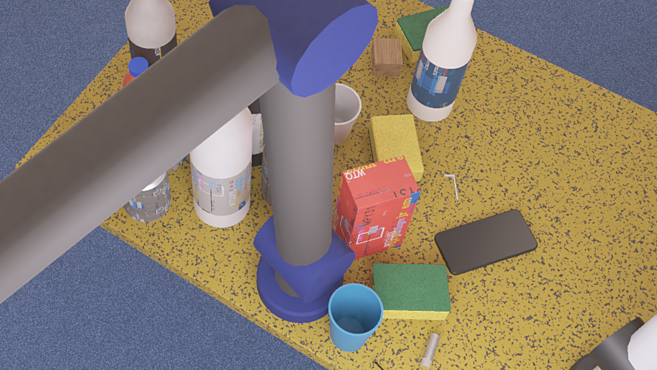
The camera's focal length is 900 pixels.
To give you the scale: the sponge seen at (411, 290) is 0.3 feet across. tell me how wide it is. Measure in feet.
0.3 feet

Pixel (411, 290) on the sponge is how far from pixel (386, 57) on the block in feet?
1.2 feet

